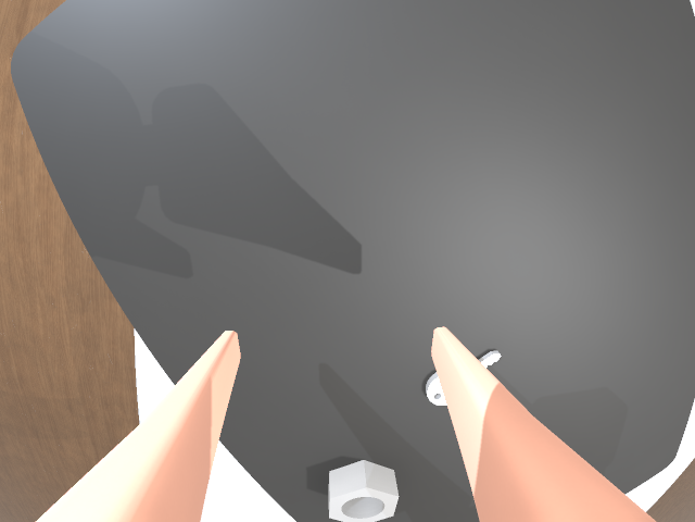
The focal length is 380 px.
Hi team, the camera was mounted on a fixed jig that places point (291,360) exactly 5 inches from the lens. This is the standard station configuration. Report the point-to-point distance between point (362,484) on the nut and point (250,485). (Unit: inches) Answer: It comes to 2 inches.
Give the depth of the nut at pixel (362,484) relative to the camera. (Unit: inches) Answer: 5 inches.
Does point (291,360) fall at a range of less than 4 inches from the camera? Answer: no
